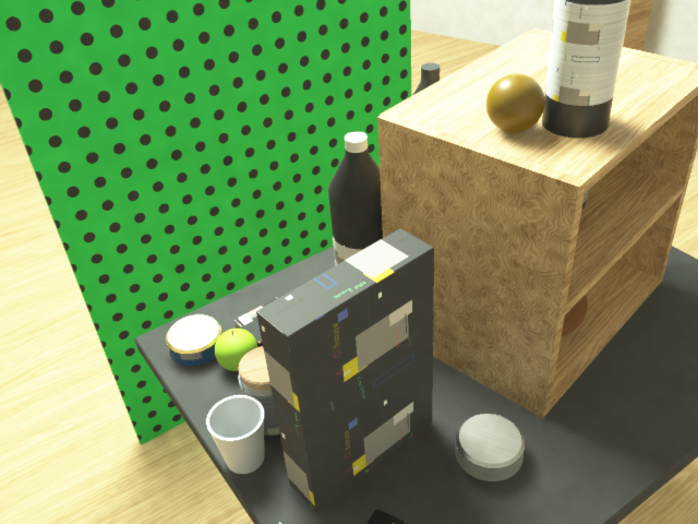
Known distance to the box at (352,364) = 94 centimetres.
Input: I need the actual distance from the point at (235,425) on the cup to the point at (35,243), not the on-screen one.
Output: 223 centimetres
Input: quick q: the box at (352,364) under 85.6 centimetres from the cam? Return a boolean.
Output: false
